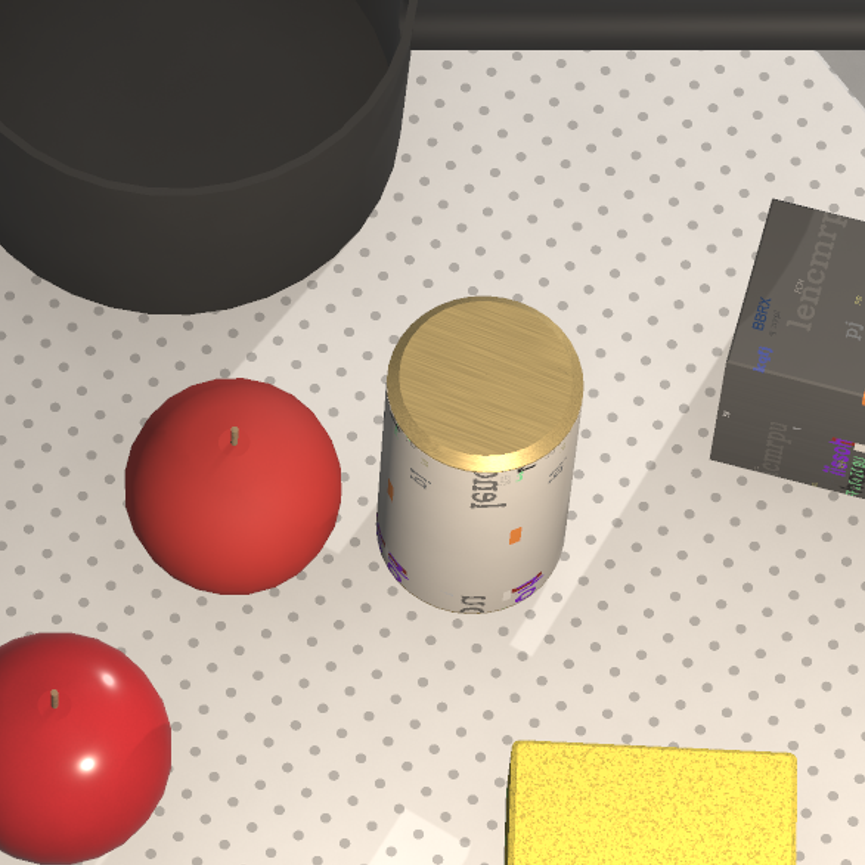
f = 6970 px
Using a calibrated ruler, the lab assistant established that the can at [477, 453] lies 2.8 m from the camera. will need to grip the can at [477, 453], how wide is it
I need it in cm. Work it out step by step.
Depth ≈ 280.0 cm, as given
Edge pixels: (382, 444), (573, 465)
Span in pixels = √((573 - 382)² + (465 - 444)²) = 192 px
Real span = depth · span in pixels / focal length = 280.0 · 192 / 6970 = 7.7 cm
